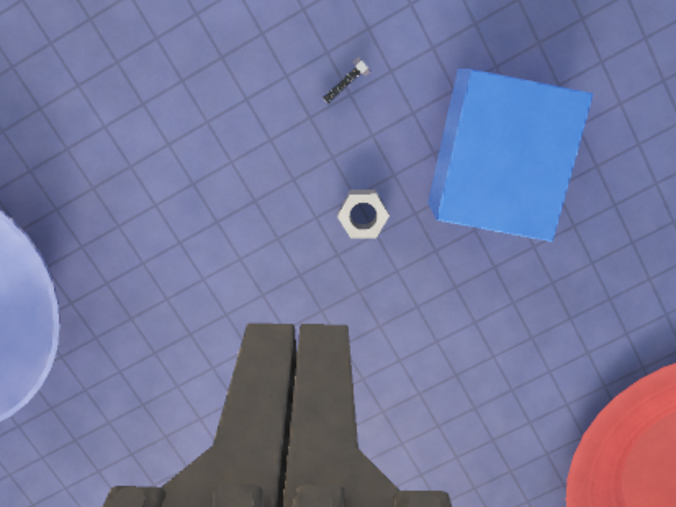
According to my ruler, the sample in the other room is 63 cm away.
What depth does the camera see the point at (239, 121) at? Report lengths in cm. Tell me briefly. 36.9 cm, roughly.
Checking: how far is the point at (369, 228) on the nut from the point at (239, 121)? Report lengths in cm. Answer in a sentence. It comes to 9.6 cm.
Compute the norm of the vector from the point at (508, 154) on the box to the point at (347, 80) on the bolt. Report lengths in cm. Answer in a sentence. My estimate is 9.7 cm.
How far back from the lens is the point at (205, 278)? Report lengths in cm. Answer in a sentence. The camera is 39.7 cm from the point at (205, 278).
